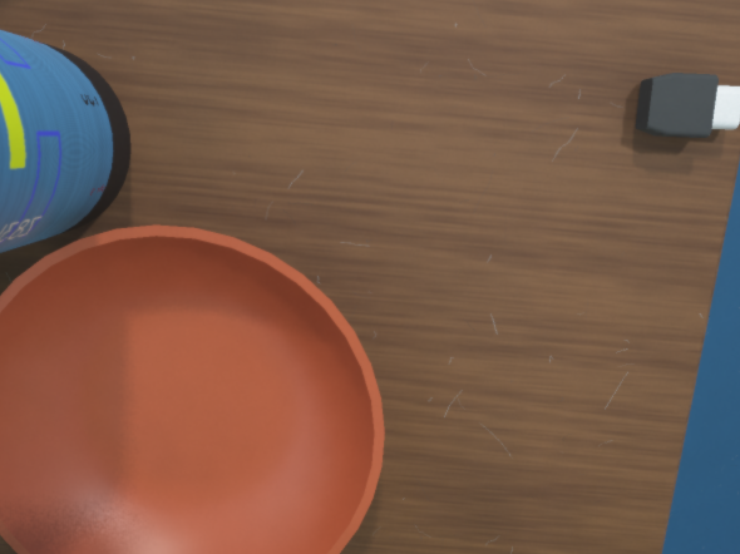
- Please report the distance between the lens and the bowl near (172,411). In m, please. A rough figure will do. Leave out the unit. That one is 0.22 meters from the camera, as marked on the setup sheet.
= 0.22
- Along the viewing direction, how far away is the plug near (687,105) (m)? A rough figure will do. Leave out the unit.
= 0.19
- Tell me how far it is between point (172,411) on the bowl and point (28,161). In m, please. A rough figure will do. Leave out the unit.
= 0.1
